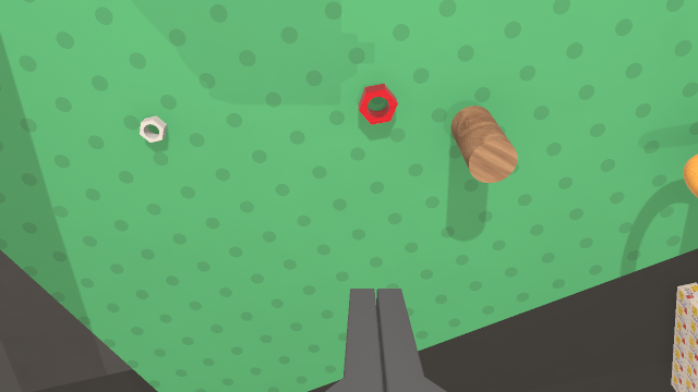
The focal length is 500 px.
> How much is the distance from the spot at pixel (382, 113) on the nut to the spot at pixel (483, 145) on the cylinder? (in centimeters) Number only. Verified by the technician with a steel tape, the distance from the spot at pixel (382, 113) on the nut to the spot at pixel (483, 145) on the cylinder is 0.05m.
5
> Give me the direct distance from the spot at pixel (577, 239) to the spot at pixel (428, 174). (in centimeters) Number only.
9.3
